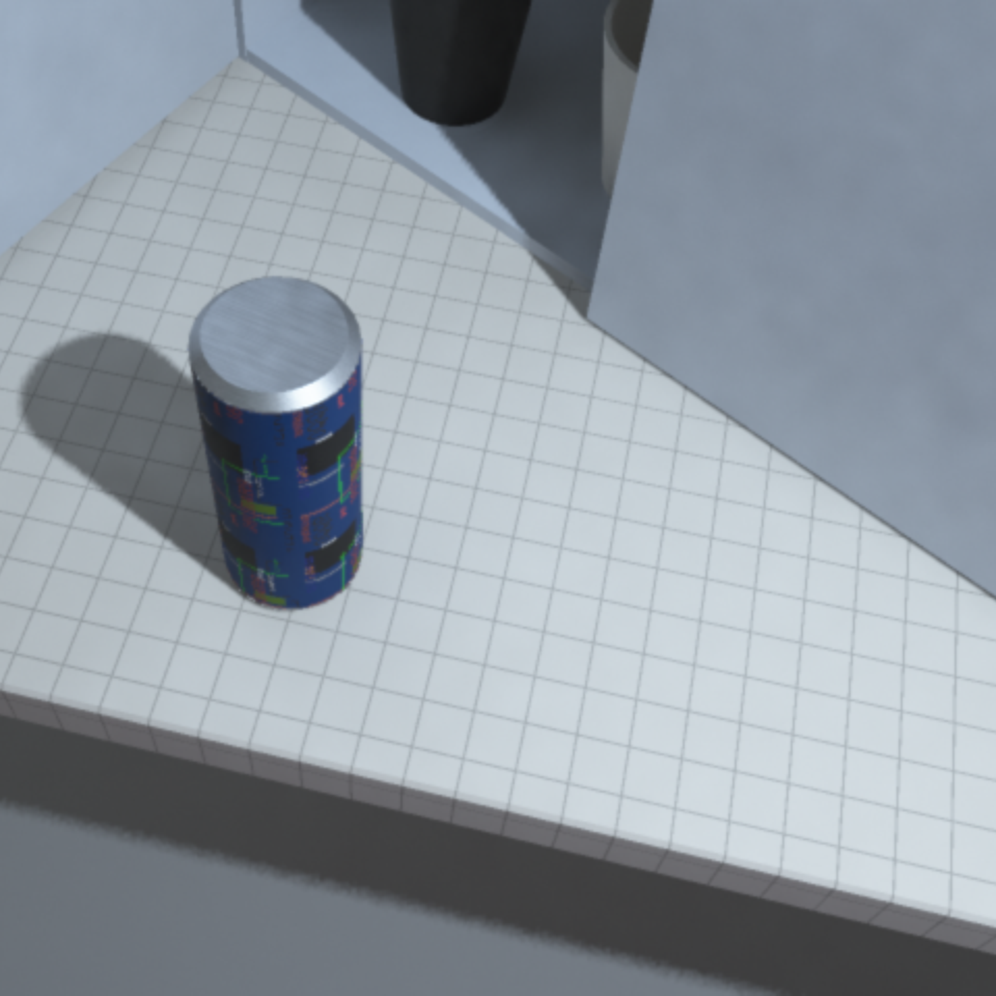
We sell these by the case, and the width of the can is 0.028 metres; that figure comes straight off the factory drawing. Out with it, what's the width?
0.028 metres
